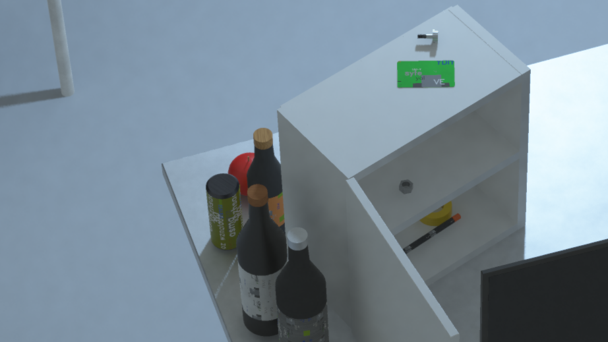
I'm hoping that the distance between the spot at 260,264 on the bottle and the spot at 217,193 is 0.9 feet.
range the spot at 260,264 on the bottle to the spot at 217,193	0.7 feet
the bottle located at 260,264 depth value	13.7 feet
